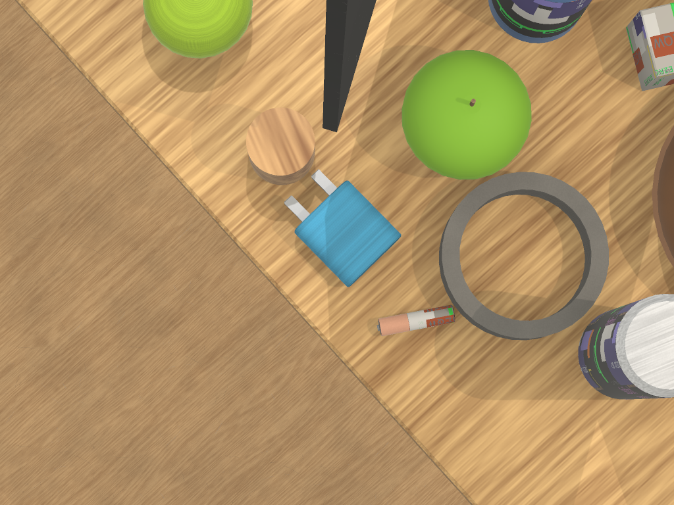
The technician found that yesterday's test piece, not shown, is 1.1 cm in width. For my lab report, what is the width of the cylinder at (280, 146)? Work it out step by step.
Depth ~ 97.4 cm
Edges: (246, 145), (314, 145)
Size in the image = 314 - 246 = 68 px
Focal length ~ 1720 px
Real size = depth * size in the image / focal length = 97.4 * 68 / 1720 = 3.9 cm
